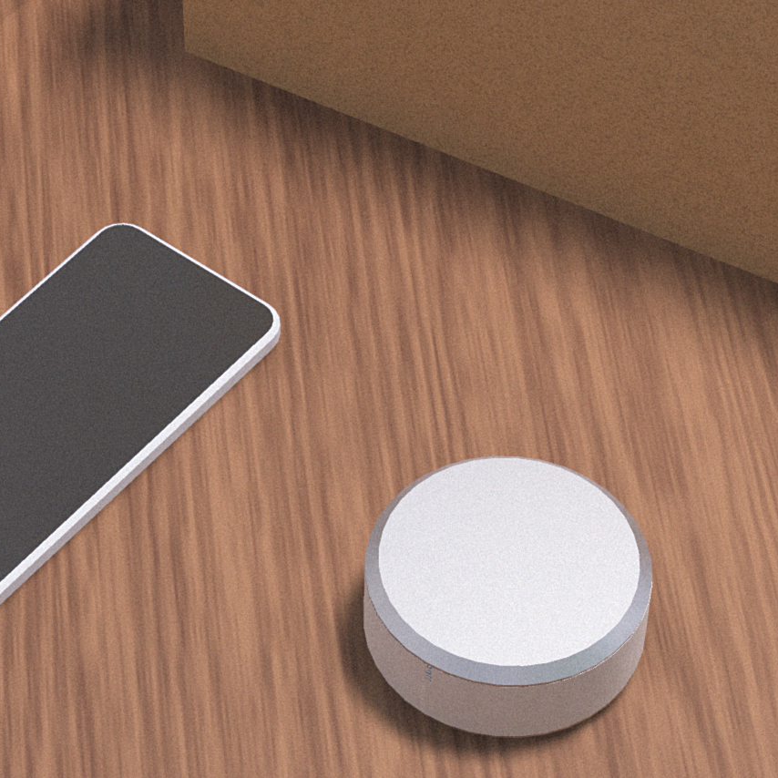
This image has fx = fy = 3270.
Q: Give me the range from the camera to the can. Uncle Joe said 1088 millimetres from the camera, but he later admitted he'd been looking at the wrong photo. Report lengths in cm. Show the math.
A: Physical span ≈ 8.3 cm
Endpoints: (365, 594), (650, 599)
Apparent span = sqrt((650 - 365)^2 + (599 - 594)^2) = 285 px
Depth = focal length * physical span / apparent span = 3270 * 8.3 / 285 = 95.2 cm
